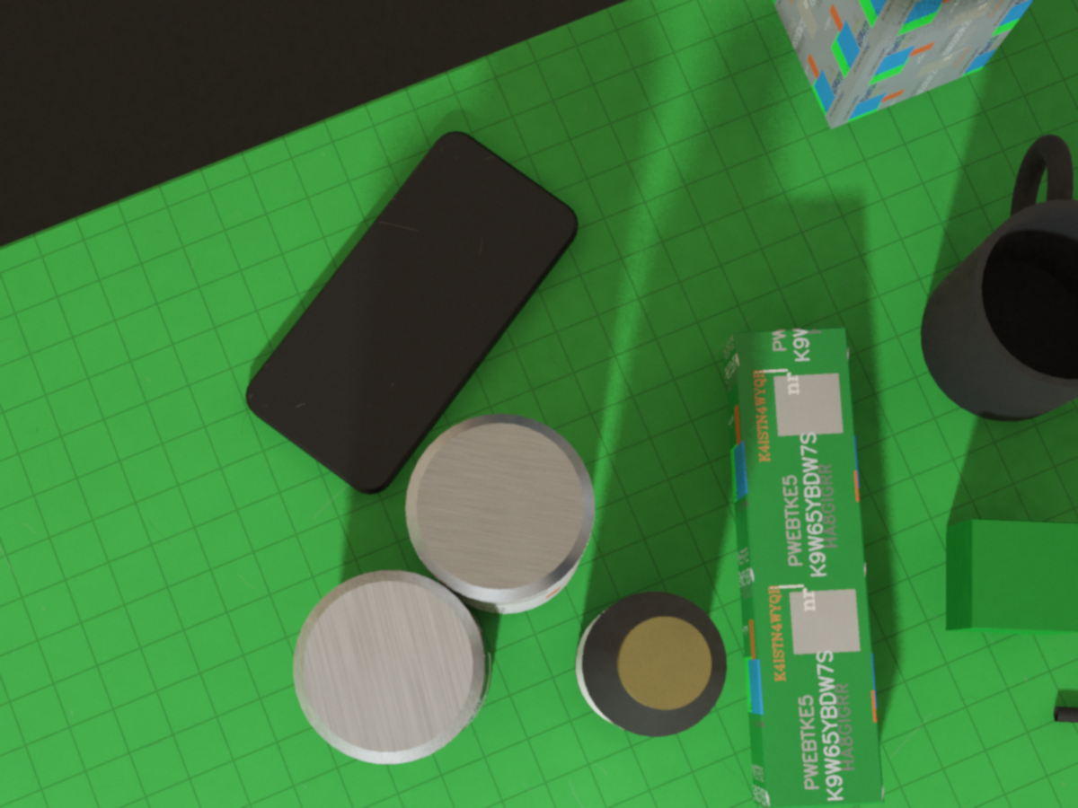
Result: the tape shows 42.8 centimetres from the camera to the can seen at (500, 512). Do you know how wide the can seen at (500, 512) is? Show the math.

Distance from the camera = 42.8 cm (from the question)
Endpoints: (433, 441), (570, 578)
Size in the image = √((570 − 433)² + (578 − 441)²) = 194 px
Focal length ≈ 1710 px
True size = distance from the camera × size in the image ÷ focal length = 42.8 × 194 ÷ 1710 = 4.9 cm
